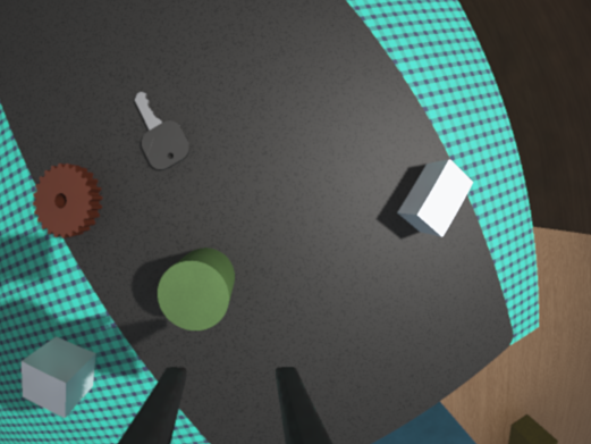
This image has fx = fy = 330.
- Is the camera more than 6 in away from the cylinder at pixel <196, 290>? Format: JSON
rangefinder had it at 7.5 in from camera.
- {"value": true}
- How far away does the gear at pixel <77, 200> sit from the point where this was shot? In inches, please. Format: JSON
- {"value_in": 8.4}
